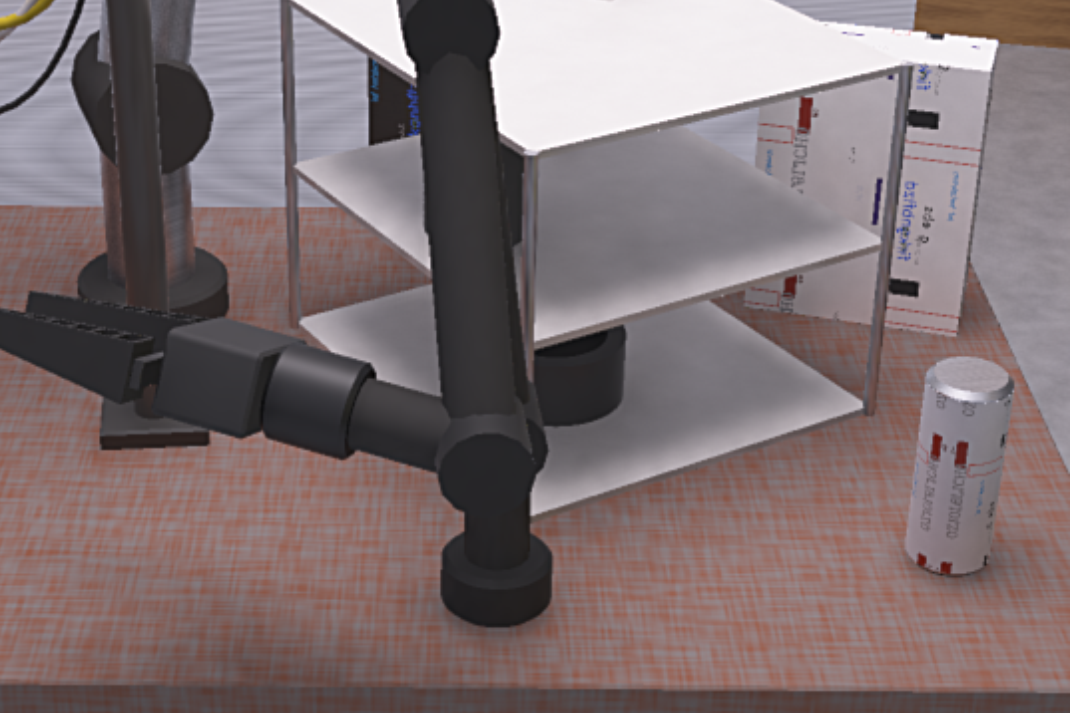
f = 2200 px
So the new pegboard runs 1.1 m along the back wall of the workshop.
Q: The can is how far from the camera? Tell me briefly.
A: The depth is 1.34 m.
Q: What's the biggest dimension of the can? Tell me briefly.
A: That's around 0.14 m.
